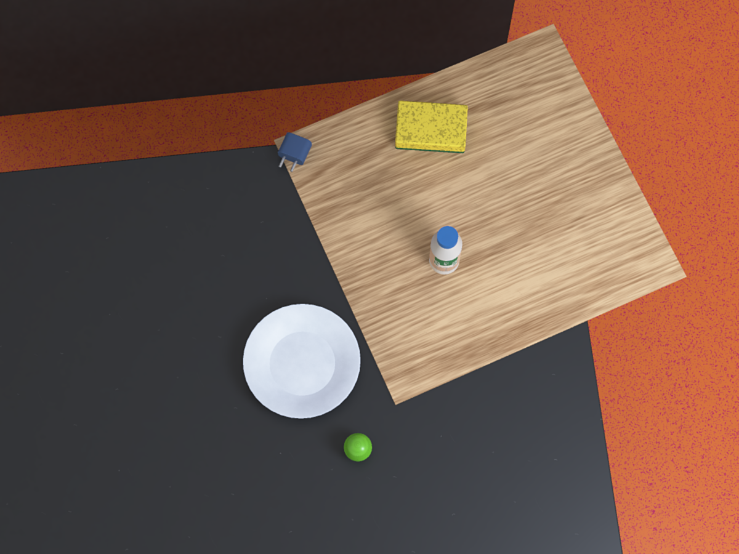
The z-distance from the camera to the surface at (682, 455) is 2.82 meters.
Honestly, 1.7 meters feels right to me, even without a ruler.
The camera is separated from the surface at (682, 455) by 2.82 meters.
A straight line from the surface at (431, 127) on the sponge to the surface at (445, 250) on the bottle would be 0.23 meters long.
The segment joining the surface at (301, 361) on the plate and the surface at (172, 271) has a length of 0.24 meters.
